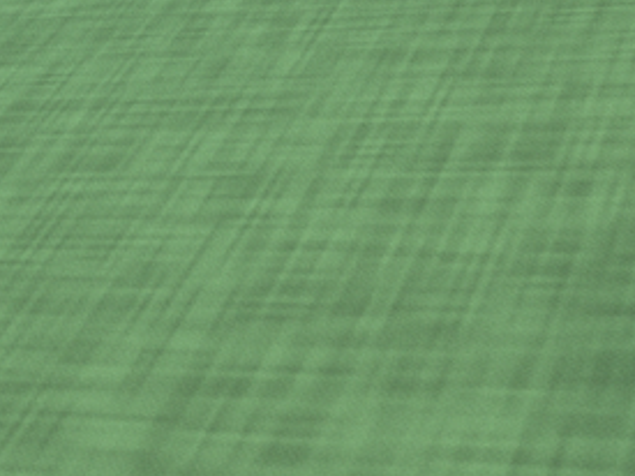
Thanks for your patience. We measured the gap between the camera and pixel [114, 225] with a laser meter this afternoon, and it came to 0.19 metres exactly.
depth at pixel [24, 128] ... 0.218 metres
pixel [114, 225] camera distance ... 0.19 metres
